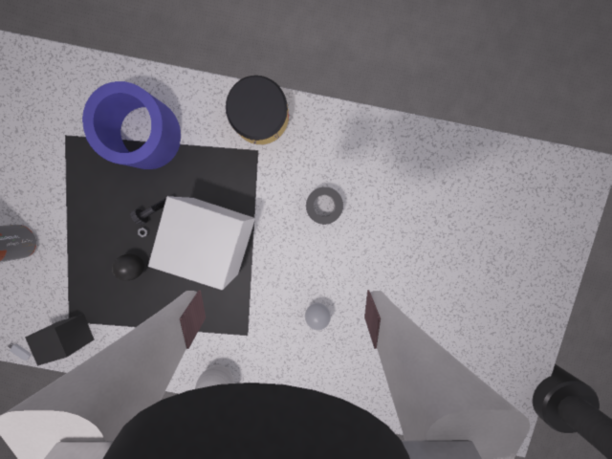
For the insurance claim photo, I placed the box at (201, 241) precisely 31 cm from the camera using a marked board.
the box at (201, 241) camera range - 31 cm
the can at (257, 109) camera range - 33 cm
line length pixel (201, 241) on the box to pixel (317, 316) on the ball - 19 cm
